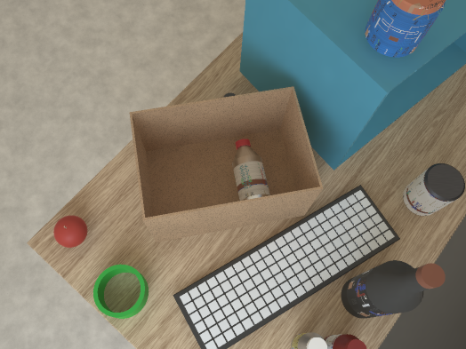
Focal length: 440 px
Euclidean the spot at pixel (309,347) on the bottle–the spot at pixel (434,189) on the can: 36.4 centimeters
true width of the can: 7 centimeters
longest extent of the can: 12.1 centimeters
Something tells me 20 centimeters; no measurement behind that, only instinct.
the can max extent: 12.1 centimeters
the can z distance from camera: 80.6 centimeters
